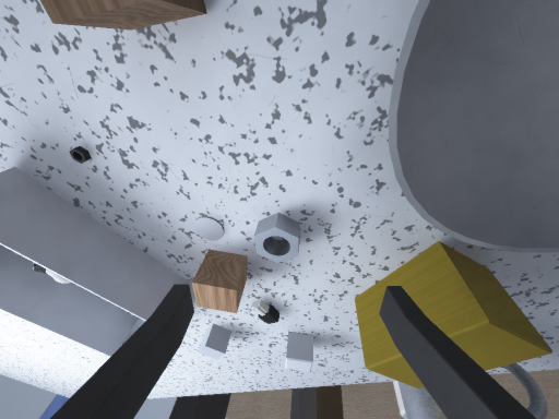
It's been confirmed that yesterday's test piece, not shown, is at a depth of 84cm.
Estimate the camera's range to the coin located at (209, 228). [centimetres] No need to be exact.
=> 18
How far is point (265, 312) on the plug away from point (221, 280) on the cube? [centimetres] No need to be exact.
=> 9
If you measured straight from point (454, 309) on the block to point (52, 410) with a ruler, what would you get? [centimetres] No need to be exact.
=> 161
